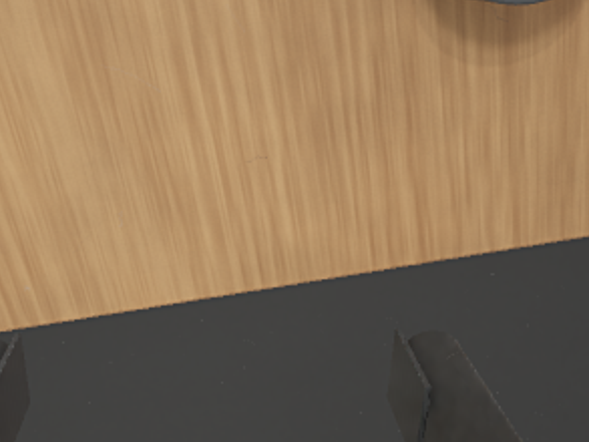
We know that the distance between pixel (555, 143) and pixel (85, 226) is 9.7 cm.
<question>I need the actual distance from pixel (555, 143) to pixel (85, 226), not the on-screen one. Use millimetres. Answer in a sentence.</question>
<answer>Pixel (555, 143) and pixel (85, 226) are 97 mm apart.</answer>
